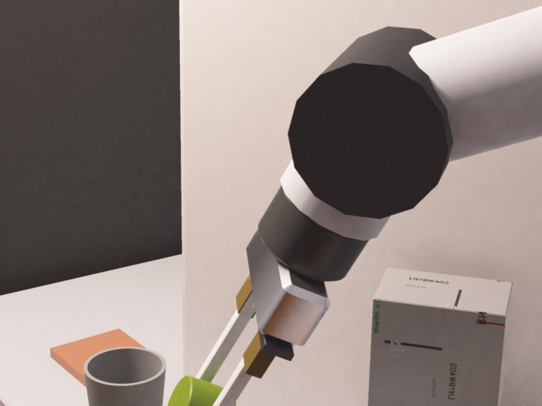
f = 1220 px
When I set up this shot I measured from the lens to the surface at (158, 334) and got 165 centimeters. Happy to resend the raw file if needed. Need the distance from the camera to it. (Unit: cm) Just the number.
165
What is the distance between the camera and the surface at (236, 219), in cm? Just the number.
138
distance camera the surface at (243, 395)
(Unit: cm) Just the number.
146
